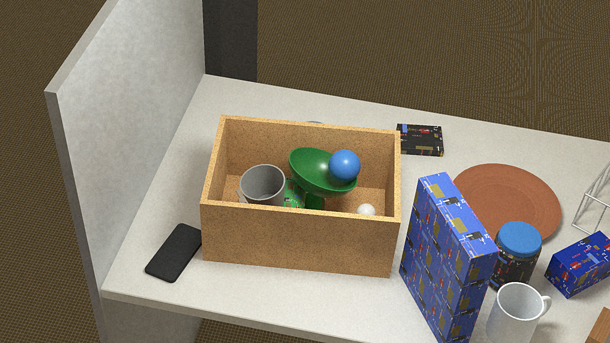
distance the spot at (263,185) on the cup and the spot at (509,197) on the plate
About 0.57 metres.

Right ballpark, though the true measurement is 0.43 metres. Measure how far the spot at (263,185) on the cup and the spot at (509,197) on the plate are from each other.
0.43 metres.

